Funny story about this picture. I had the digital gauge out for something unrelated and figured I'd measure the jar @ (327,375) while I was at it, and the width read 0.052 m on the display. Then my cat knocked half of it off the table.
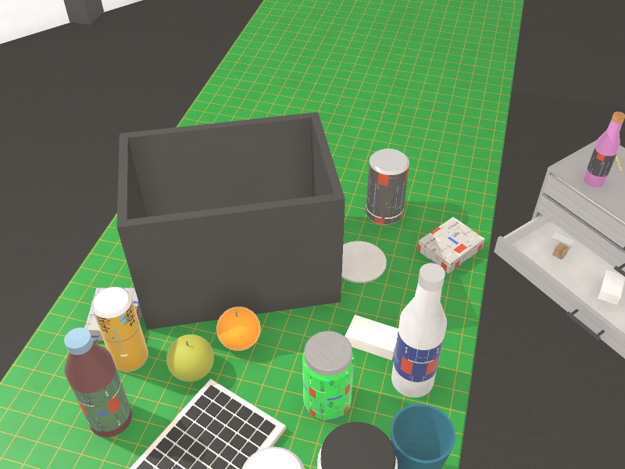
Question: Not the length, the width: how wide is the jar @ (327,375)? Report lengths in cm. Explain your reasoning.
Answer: Real span = 5.2 cm (given)
Answer: 5.2 cm
